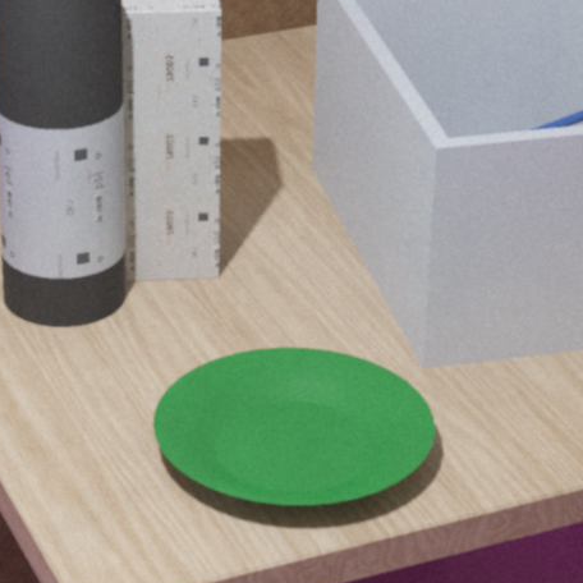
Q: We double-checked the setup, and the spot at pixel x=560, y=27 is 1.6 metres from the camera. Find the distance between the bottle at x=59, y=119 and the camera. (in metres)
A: 1.38 metres
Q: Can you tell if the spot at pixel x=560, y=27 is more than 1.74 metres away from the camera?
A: no
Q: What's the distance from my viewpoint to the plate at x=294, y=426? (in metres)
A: 1.35 metres
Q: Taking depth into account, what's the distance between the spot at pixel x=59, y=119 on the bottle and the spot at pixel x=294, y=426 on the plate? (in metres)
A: 0.23 metres
